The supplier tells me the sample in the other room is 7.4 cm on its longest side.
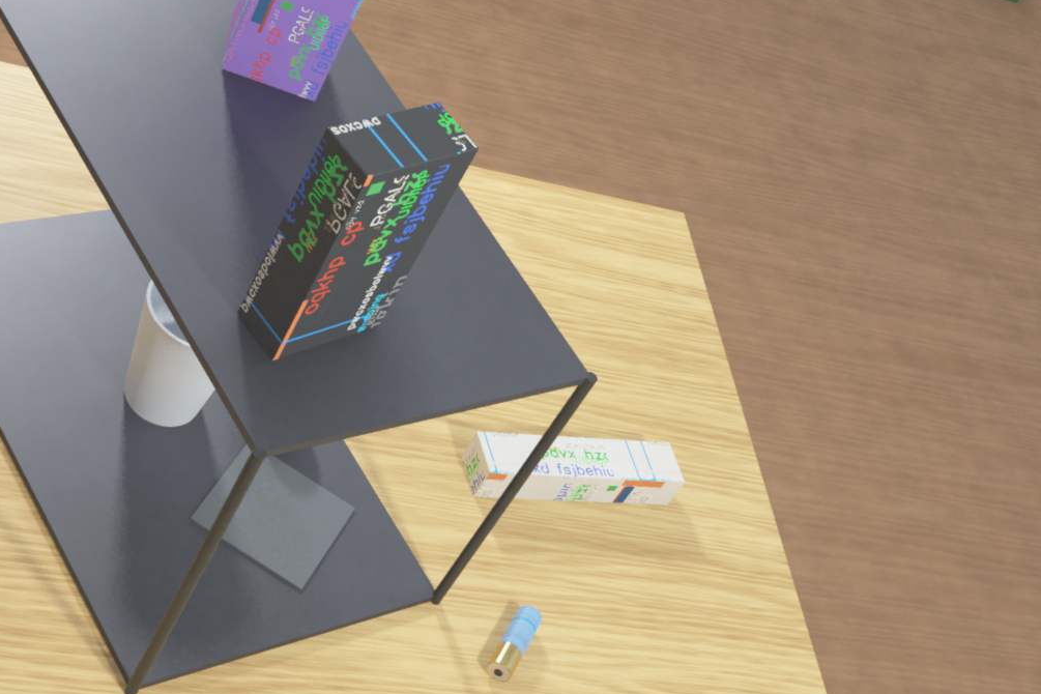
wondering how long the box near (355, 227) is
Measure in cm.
18.9 cm
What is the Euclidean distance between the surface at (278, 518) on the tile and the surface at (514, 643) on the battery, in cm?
21.3 cm
